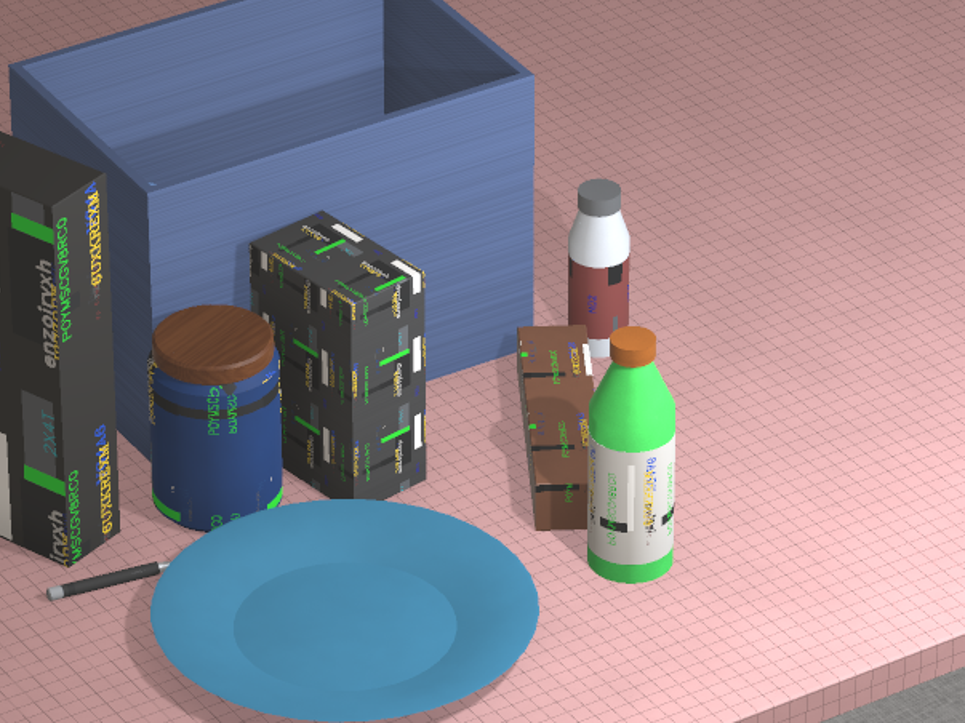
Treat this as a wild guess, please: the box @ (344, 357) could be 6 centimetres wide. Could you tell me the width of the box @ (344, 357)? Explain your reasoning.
Distance from the camera ≈ 415.4 cm
Edge pixels: (280, 355), (424, 355)
Apparent span = 424 - 280 = 144 px
Focal length ≈ 6200 px
Real span = distance from the camera × apparent span / focal length = 415.4 × 144 / 6200 = 9.6 cm
